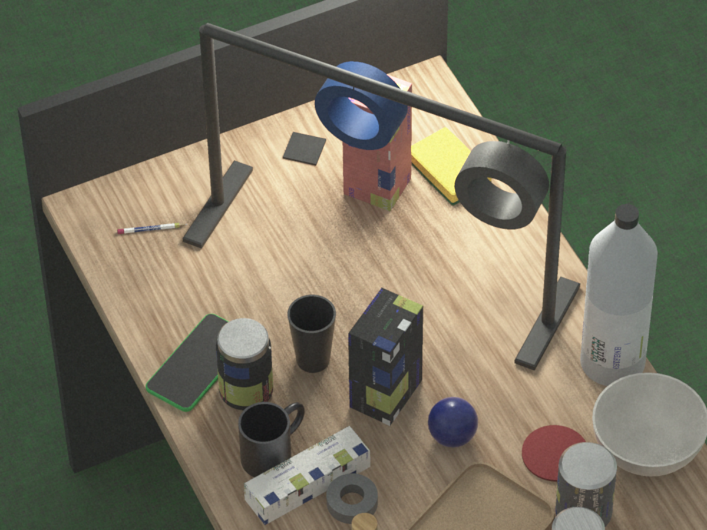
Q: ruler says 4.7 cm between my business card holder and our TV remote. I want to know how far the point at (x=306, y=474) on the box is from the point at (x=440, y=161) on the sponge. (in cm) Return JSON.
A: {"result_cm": 58}
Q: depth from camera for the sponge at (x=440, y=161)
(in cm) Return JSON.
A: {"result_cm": 417}
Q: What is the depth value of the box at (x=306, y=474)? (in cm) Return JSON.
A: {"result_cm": 382}
